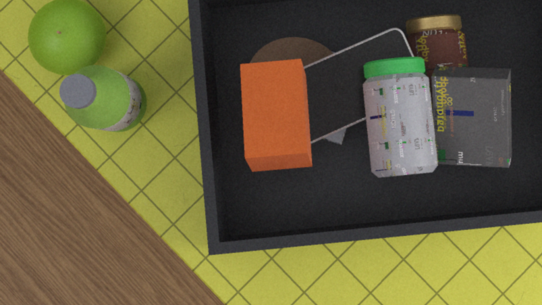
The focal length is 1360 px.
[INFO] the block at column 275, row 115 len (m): 0.1
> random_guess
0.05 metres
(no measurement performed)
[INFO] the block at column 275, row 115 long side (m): 0.1
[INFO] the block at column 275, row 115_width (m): 0.06
